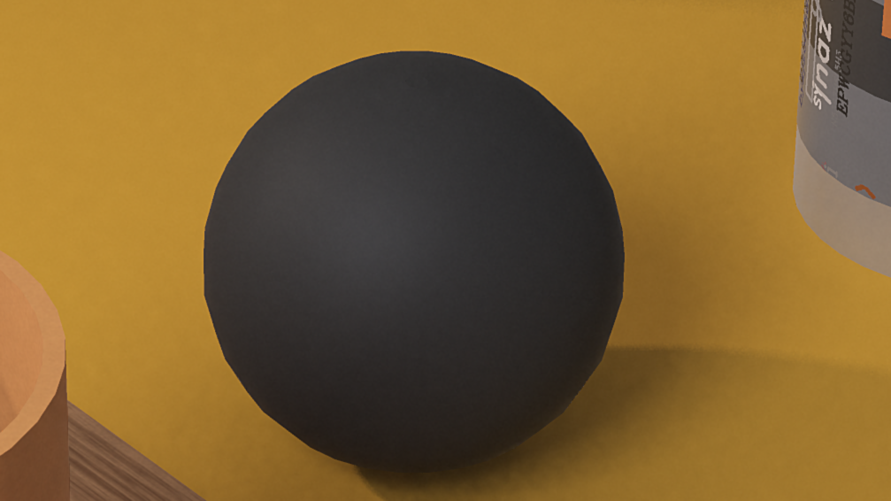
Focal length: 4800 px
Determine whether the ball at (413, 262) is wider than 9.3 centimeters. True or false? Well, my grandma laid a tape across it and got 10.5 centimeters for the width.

True.

